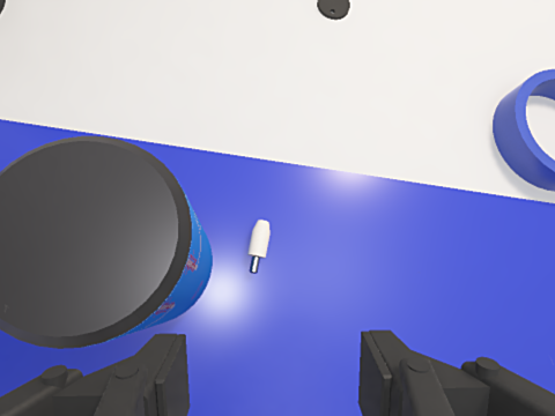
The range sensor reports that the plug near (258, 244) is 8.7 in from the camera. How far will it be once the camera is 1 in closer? 7.7 in
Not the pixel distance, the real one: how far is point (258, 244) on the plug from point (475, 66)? 9.5 in
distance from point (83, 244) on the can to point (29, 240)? 0.7 in
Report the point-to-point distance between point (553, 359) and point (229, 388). 8.6 in
